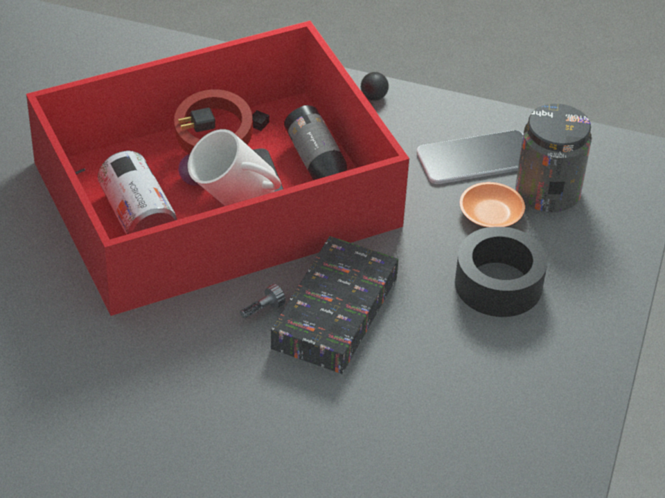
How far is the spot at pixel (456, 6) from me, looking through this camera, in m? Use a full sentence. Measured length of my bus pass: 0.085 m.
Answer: Relative to the camera, the spot at pixel (456, 6) sits at a depth of 4.1 m.
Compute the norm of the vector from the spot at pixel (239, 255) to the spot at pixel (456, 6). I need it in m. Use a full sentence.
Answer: Taking depth into account, the spot at pixel (239, 255) and the spot at pixel (456, 6) are 2.12 m apart.
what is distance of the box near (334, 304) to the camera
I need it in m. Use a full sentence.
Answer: The distance from the camera to the box near (334, 304) is 2.06 m.
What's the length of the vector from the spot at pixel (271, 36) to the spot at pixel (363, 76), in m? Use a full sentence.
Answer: The 3D distance between the spot at pixel (271, 36) and the spot at pixel (363, 76) comes to 0.19 m.
